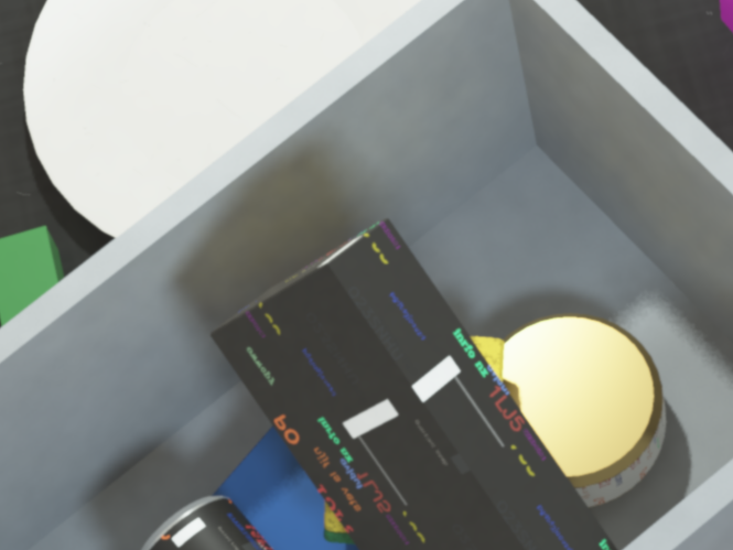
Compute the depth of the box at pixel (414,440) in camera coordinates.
4 feet
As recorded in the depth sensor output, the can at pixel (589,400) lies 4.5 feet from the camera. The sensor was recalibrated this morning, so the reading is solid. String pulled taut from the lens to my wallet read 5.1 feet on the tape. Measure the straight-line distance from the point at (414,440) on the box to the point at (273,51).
1.2 feet
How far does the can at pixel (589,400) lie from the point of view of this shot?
4.5 feet
